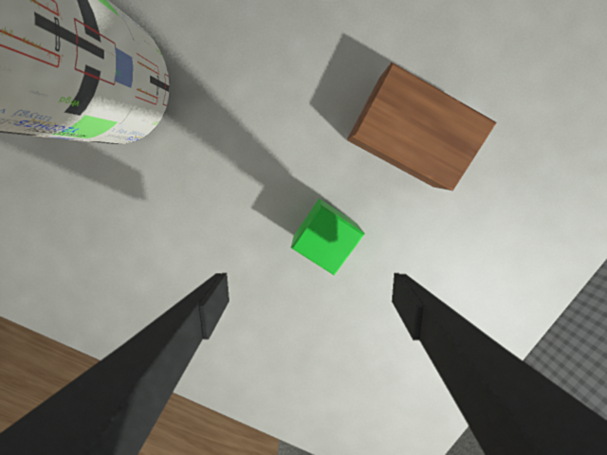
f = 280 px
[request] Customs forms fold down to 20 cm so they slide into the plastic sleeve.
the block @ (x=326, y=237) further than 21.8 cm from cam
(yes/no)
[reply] no
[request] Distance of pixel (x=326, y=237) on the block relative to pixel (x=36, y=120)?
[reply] 12.1 cm
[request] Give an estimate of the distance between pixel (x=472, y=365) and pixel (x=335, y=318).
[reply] 12.4 cm
